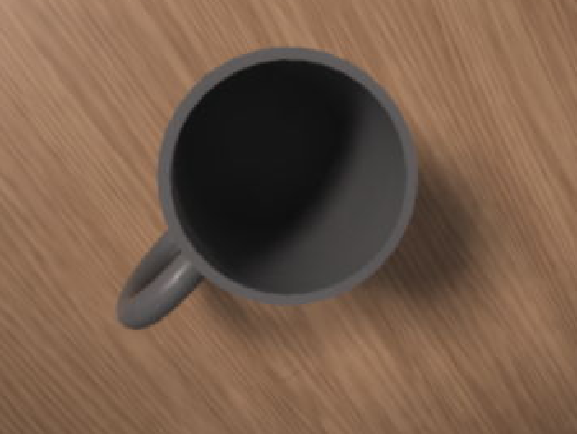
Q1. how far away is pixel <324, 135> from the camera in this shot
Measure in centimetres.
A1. 27.5 centimeters

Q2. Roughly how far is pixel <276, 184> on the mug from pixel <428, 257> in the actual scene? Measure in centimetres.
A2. 7.6 centimeters

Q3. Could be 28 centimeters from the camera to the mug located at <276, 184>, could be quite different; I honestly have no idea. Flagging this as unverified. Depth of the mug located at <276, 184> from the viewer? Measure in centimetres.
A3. 27.7 centimeters

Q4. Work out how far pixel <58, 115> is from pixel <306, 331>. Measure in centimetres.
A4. 13 centimeters

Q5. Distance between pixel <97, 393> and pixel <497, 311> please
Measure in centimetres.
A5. 17.9 centimeters

